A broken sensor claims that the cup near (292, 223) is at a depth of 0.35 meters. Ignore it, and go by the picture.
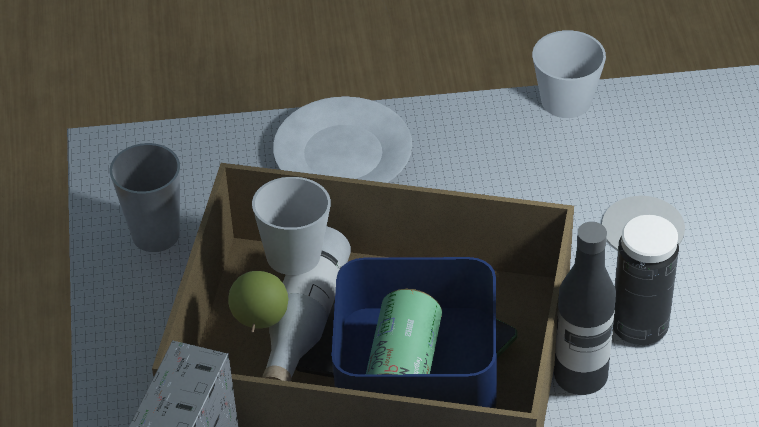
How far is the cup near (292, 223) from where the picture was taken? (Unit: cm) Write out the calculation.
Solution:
Actual span ≈ 10.6 cm
Edge pixels: (284, 177), (308, 271)
Apparent span = √((308 - 284)² + (271 - 177)²) = 97 px
Focal length ≈ 2030 px
Distance = focal length × actual span / apparent span = 2030 × 10.6 / 97 = 221.8 cm
